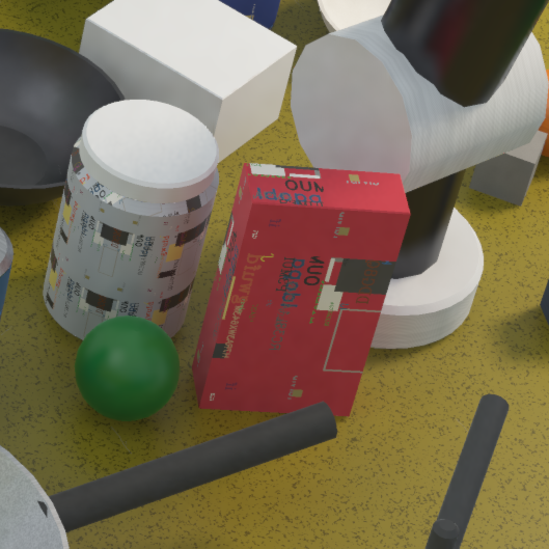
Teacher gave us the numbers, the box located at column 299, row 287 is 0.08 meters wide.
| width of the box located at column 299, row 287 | 0.08 meters |
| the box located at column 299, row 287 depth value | 1.48 meters |
